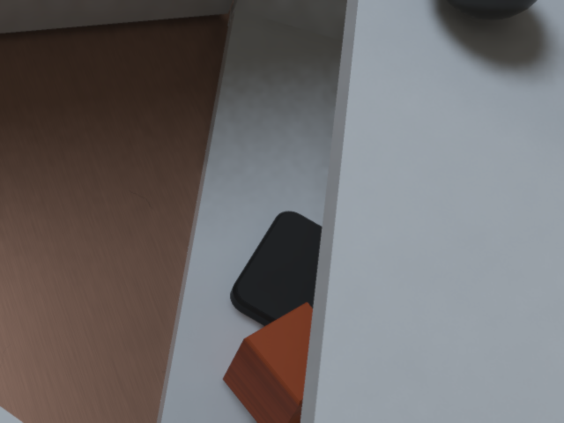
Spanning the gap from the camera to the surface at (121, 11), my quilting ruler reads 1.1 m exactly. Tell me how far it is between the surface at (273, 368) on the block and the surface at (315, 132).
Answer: 0.248 m.
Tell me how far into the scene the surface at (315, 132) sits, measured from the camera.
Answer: 1.083 m.
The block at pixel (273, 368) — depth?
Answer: 0.888 m.
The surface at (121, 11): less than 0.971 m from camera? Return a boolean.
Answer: False
